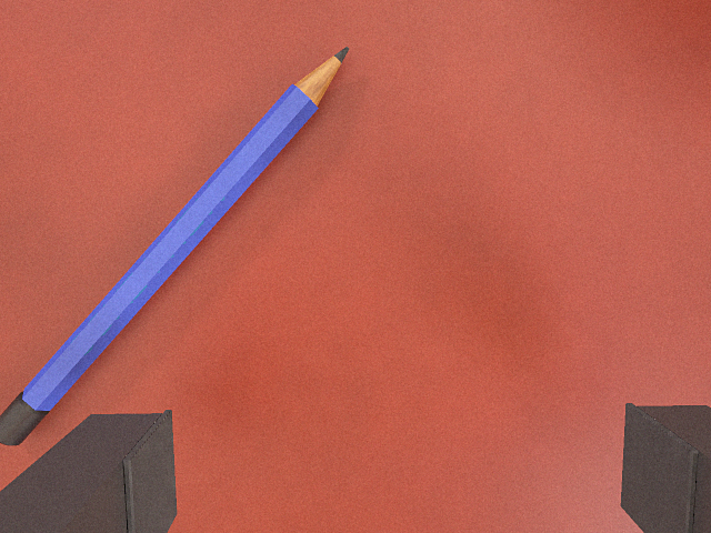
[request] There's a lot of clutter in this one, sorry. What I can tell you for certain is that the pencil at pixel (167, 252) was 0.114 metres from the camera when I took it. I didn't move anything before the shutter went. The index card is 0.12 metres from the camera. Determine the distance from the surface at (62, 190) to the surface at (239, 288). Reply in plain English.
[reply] Straight line: 0.042 metres.
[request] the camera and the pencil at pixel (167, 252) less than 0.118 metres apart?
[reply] yes
